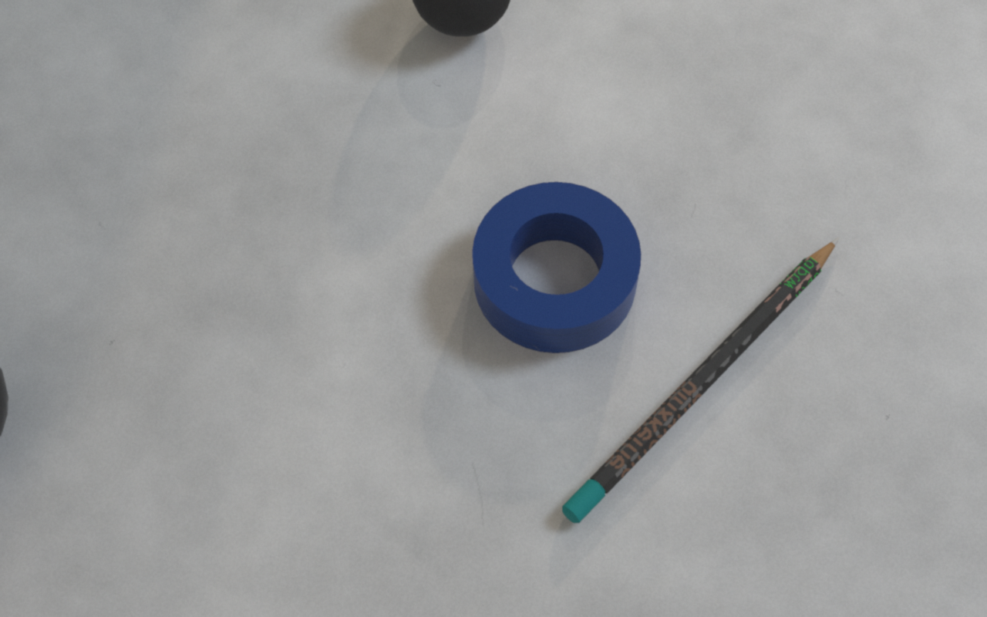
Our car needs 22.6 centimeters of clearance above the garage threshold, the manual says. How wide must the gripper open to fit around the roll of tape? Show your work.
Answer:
Depth ~ 41.9 cm
Edges: (473, 267), (640, 267)
Span in the image = 640 - 473 = 167 px
Focal length ~ 1240 px
Physical span = depth * span in the image / focal length = 41.9 * 167 / 1240 = 5.6 cm
